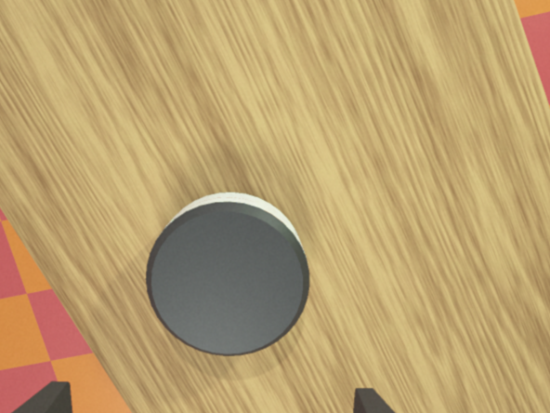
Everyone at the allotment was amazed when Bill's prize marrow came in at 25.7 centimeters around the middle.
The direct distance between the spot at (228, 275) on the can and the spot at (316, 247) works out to 6.1 centimeters.
